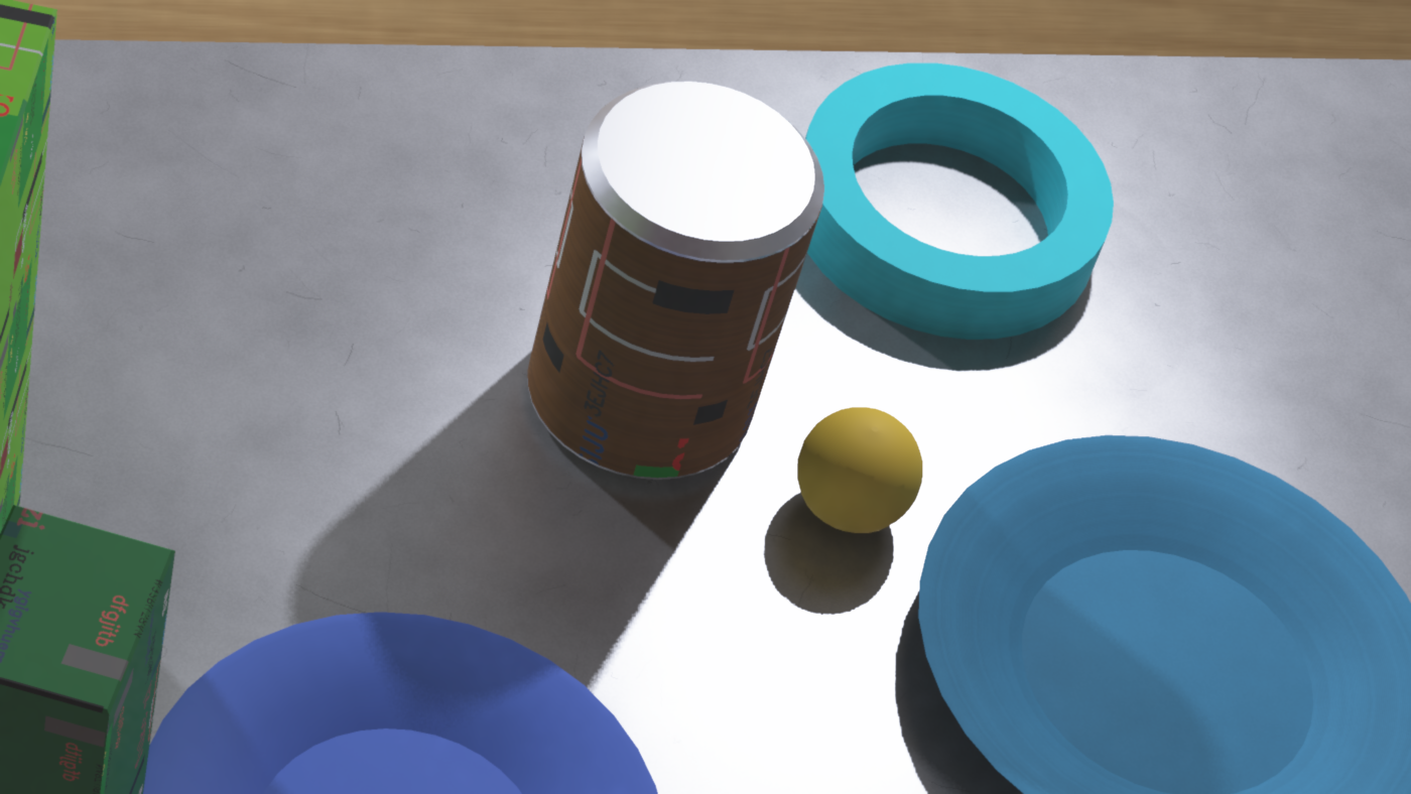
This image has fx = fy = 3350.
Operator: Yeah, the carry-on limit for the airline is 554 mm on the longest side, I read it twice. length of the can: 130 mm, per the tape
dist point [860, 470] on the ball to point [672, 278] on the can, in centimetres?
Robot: 9.7 centimetres
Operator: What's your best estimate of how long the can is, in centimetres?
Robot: 13 centimetres
